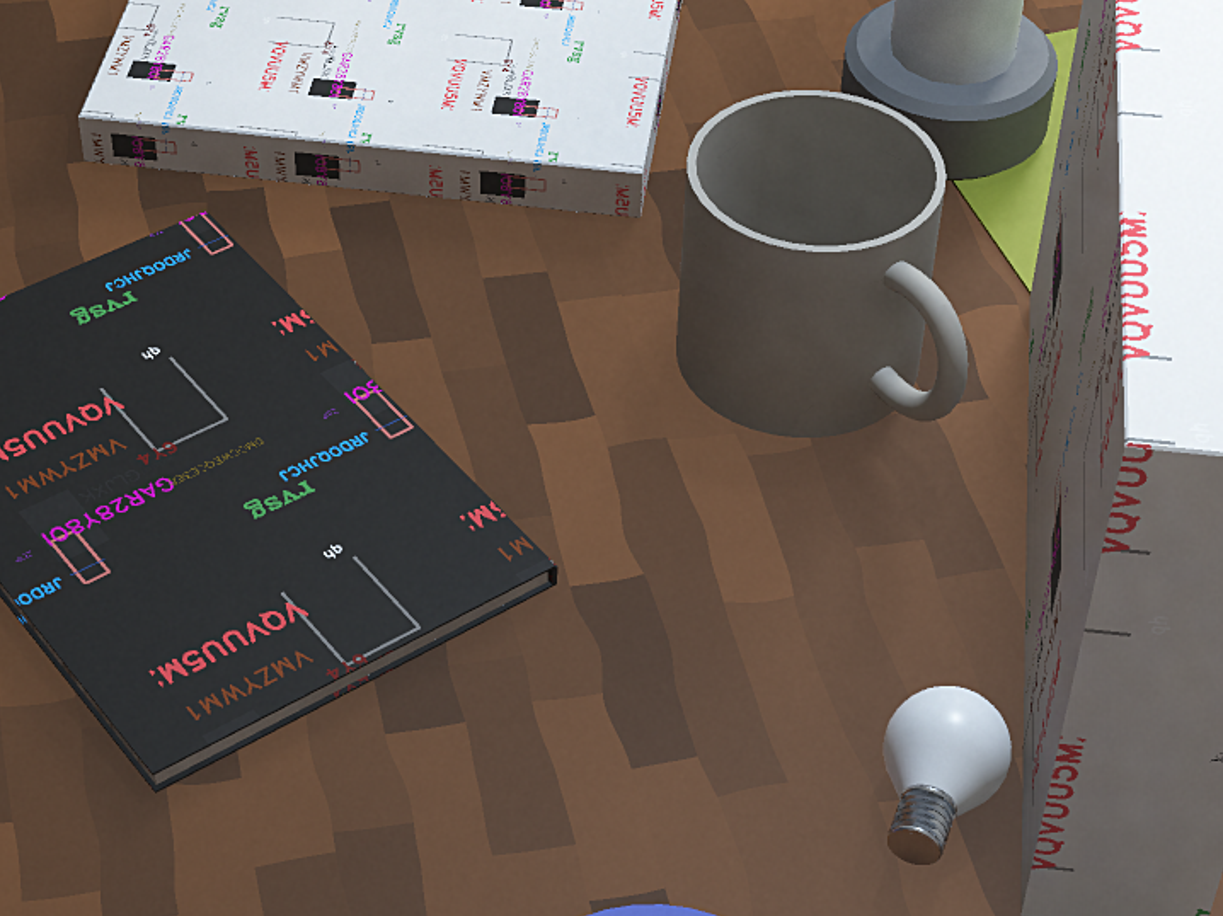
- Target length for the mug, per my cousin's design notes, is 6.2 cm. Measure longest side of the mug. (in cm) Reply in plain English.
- It measures roughly 11.9 cm.
